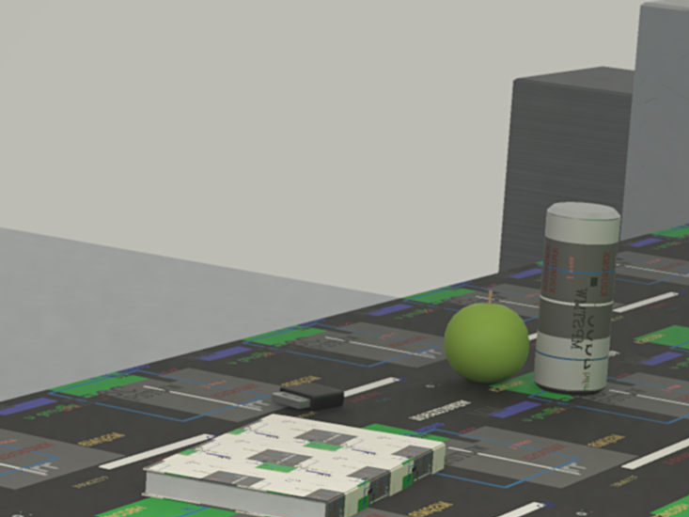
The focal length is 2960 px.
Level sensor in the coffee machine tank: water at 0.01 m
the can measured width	0.05 m
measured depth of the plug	2.02 m
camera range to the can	2.12 m
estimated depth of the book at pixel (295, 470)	1.79 m
